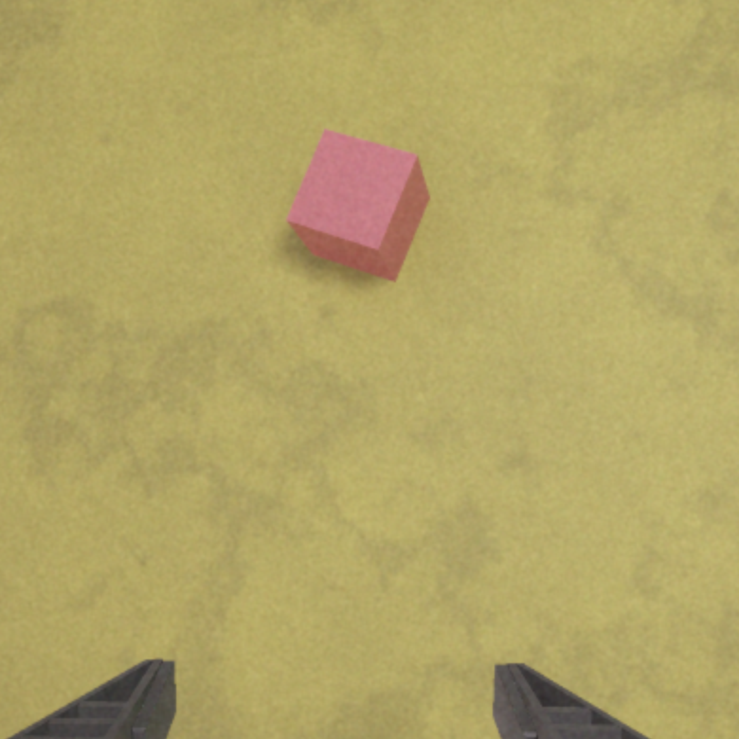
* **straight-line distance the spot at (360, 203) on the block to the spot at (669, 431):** 132 mm
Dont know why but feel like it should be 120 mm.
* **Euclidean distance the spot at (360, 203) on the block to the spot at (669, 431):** 132 mm
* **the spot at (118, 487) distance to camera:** 305 mm
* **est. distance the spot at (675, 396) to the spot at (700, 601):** 69 mm
